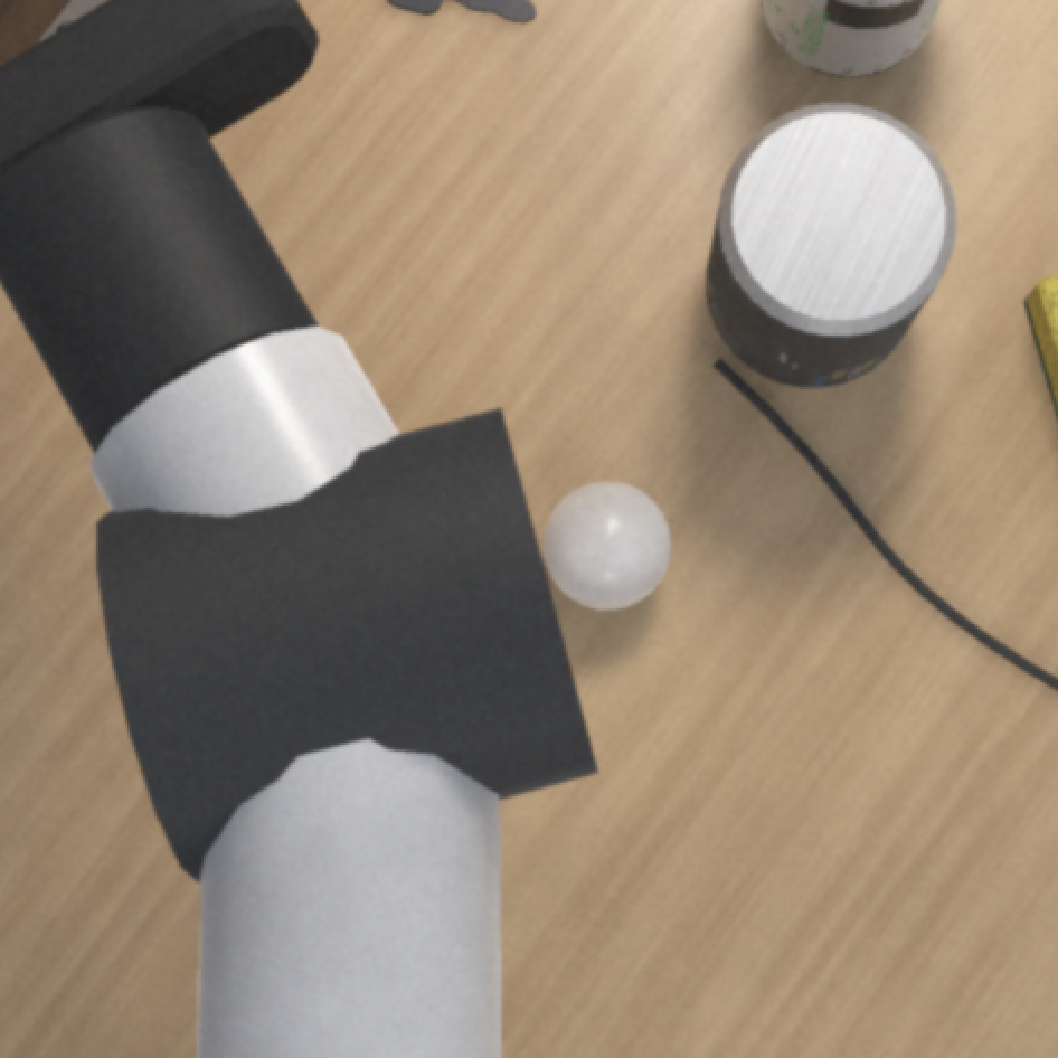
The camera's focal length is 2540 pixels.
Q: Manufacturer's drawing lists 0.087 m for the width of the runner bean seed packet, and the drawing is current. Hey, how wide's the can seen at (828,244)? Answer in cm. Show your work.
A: Distance from the camera ≈ 78.5 cm
Endpoints: (725, 185), (922, 303)
Apparent size = sqrt((922 - 725)^2 + (303 - 185)^2) = 230 px
Real size = distance from the camera * apparent size / focal length = 78.5 * 230 / 2540 = 7.1 cm
